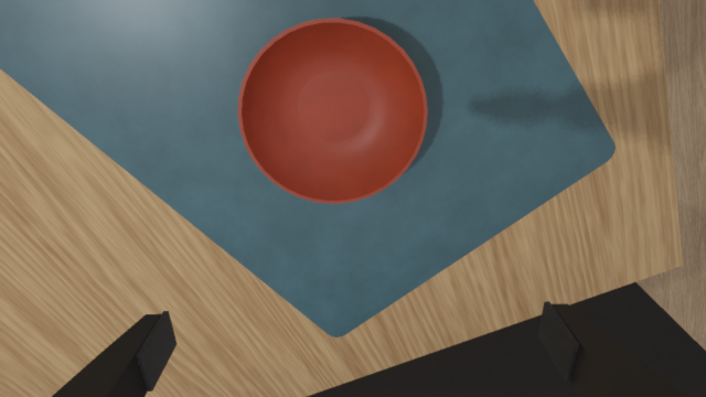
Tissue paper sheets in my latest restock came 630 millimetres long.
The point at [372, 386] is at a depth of 740 millimetres.
